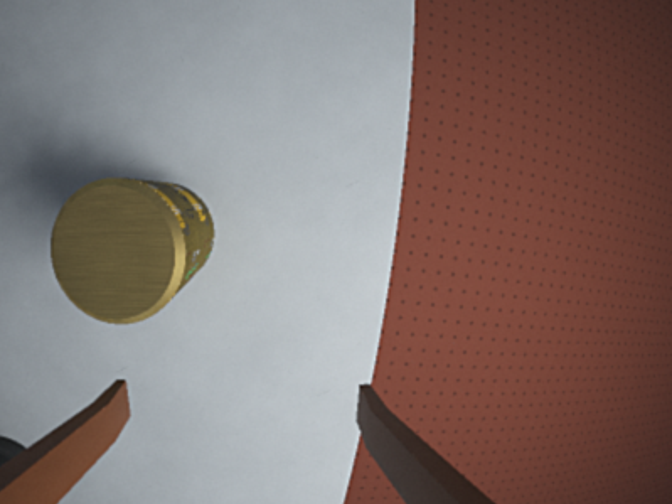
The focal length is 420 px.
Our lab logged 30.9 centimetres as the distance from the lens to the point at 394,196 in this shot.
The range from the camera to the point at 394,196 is 30.9 centimetres.
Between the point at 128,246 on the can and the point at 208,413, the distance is 18.7 centimetres.
